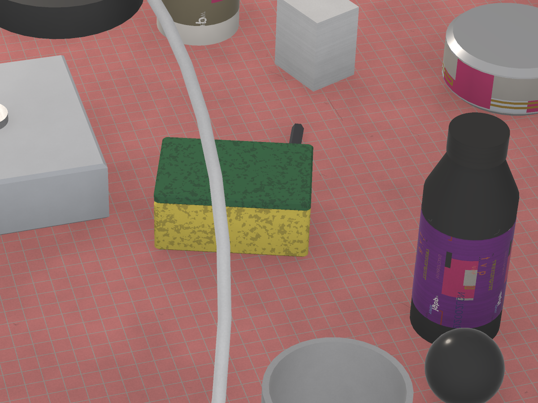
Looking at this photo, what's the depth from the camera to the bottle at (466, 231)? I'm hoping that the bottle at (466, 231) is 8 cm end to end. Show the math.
True span: about 11.6 cm
Edges: (455, 328), (480, 113)
Apparent span = sqrt((480 - 455)^2 + (328 - 113)^2) = 216 px
Focal length: about 1730 px
Depth = focal length * true span / apparent span = 1730 * 11.6 / 216 = 92.9 cm
